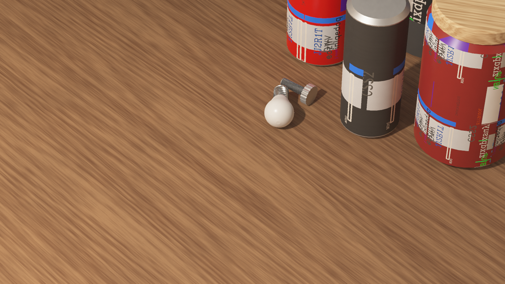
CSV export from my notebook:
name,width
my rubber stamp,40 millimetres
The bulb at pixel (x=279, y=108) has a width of 24 millimetres.
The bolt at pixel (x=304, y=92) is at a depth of 1181 millimetres.
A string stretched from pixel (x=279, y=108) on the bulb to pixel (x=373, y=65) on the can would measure 101 millimetres.
